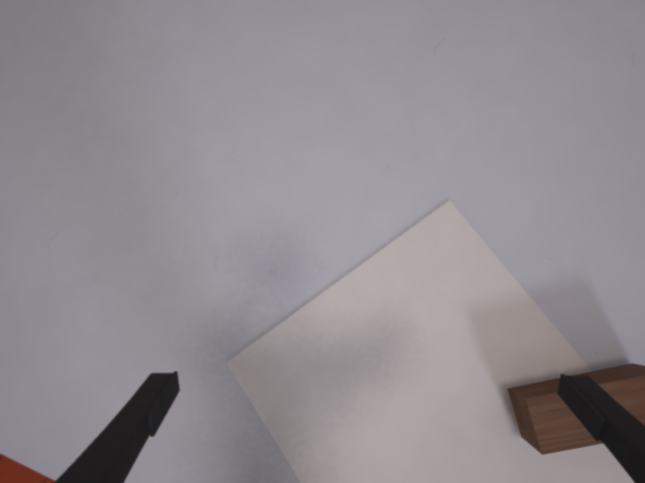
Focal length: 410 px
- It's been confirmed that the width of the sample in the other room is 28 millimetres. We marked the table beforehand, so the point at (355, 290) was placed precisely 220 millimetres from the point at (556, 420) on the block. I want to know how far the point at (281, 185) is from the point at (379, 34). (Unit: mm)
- approximately 223 millimetres
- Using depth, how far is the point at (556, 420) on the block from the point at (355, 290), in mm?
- 220 millimetres
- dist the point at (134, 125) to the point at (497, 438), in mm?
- approximately 553 millimetres
